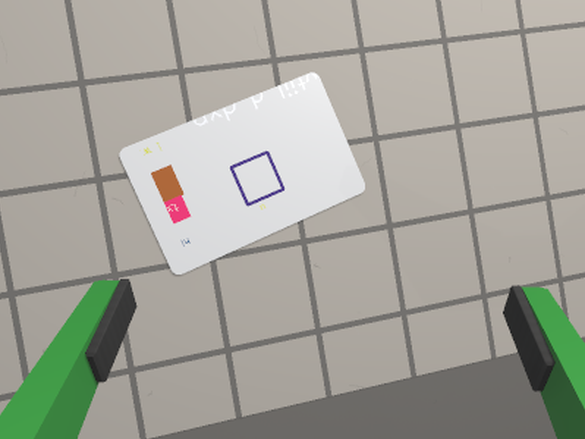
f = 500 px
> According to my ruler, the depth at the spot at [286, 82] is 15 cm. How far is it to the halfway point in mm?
75 mm
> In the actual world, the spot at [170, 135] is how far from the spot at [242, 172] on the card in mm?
23 mm
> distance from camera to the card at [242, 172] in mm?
149 mm
